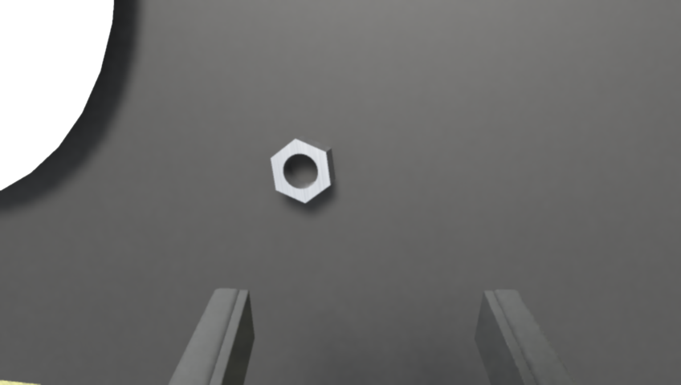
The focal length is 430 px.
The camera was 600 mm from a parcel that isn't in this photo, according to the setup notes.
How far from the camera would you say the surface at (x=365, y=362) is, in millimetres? 228
